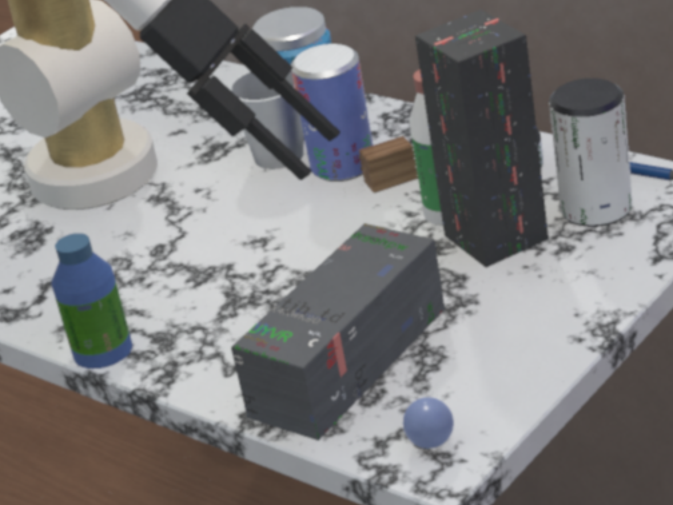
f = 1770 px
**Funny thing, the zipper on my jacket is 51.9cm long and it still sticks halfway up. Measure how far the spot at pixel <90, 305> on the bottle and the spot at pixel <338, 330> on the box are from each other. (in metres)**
~0.24 m.

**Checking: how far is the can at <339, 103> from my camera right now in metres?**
~1.7 m.

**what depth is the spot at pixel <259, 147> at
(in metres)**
~1.78 m.

